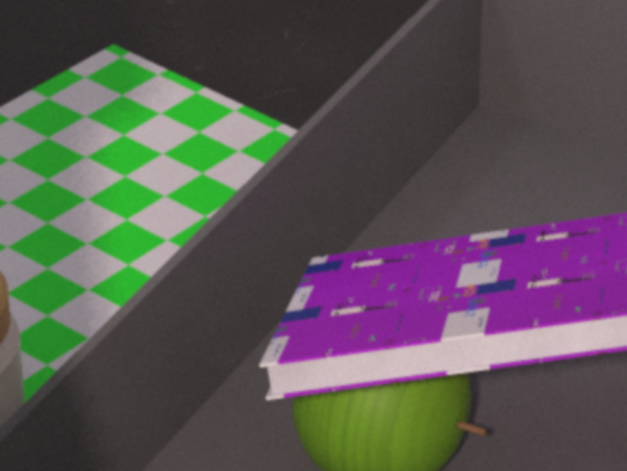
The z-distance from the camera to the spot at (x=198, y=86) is 50.6in.
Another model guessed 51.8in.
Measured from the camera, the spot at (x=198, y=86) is 50.6in away.
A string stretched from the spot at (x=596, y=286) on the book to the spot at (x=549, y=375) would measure 5.9in.
